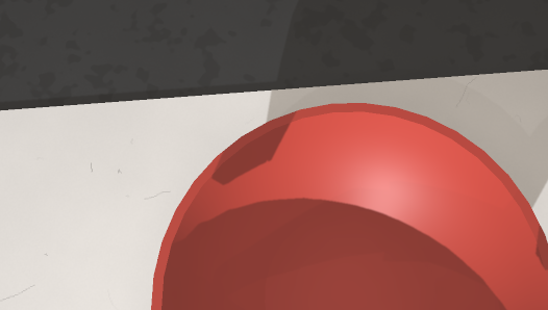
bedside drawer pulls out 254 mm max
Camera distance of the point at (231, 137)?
~191 mm
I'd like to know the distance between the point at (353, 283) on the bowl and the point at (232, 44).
~110 mm
